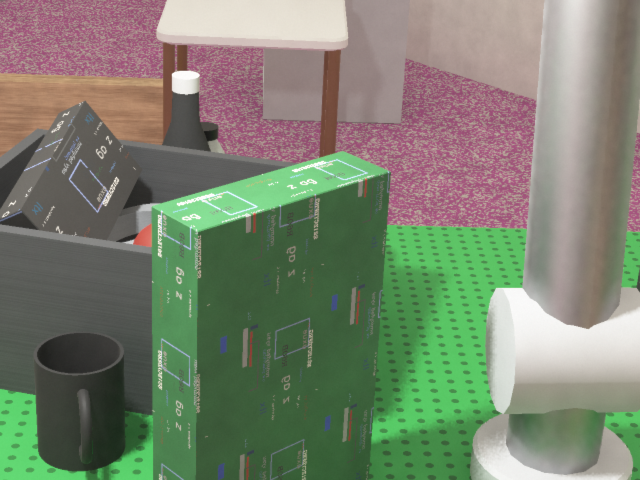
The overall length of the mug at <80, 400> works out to 0.125 metres.
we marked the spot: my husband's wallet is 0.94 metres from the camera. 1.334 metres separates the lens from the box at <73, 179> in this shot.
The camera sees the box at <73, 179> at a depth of 1.334 metres.
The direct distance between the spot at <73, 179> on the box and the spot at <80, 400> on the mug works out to 0.27 metres.
